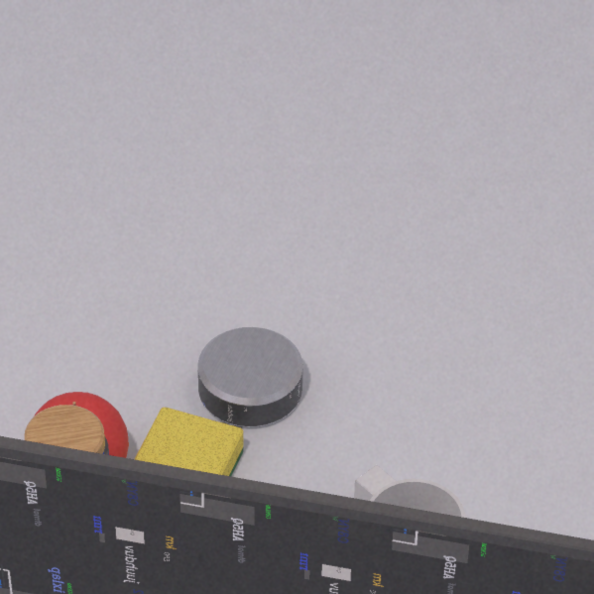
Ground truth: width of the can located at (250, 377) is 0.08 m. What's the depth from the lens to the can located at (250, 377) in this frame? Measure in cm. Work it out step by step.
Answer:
True span ≈ 8.0 cm, as given
Edge pixels: (198, 377), (301, 377)
Span in pixels = 301 - 198 = 103 px
Focal length ≈ 2530 px
Depth = focal length * true span / span in pixels = 2530 * 8.0 / 103 = 196.5 cm
